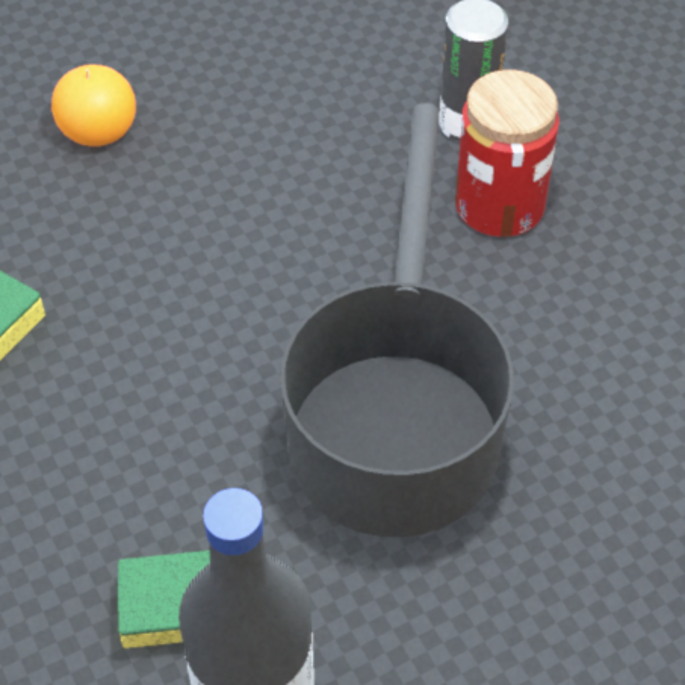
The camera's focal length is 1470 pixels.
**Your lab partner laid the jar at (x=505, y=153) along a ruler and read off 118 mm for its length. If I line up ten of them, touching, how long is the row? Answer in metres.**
1.18

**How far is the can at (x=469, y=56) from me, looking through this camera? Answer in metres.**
1.047

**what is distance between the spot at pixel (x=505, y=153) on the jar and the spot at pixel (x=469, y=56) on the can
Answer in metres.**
0.096

